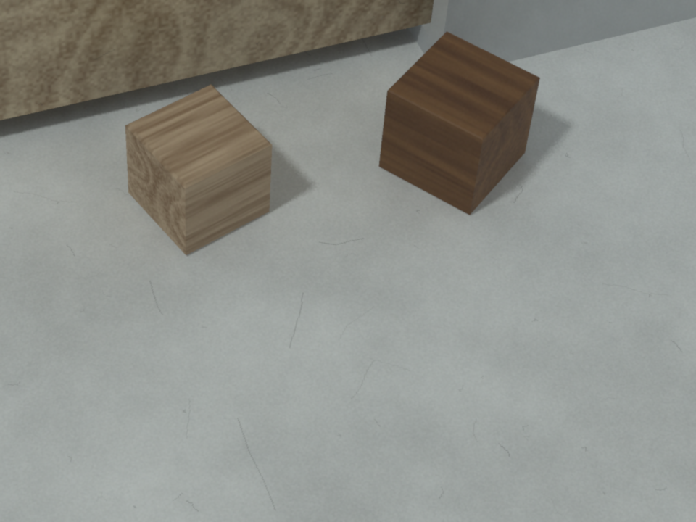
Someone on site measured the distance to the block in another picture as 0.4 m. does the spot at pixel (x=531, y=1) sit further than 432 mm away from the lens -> Yes
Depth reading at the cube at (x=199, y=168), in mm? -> Estimated at 479 mm.
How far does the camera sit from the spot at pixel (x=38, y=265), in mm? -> About 491 mm from the camera.
